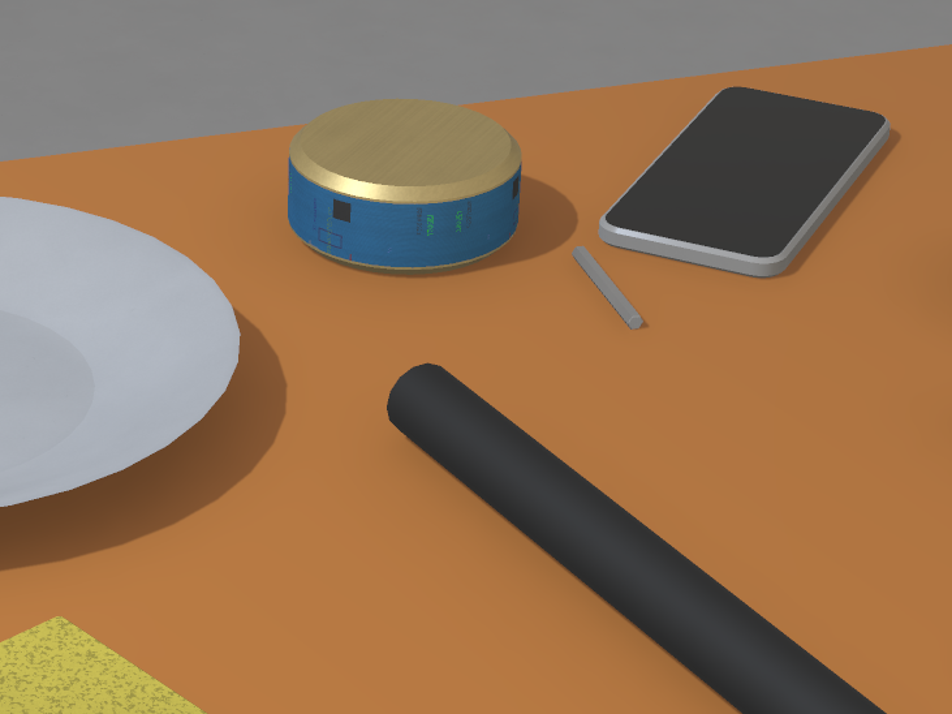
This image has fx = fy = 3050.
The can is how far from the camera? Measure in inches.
42.7 inches.
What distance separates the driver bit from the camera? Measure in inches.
42.6 inches.
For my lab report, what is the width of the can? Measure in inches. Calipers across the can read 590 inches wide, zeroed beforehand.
590 inches can't be right. It looks like about 3.3 inches.
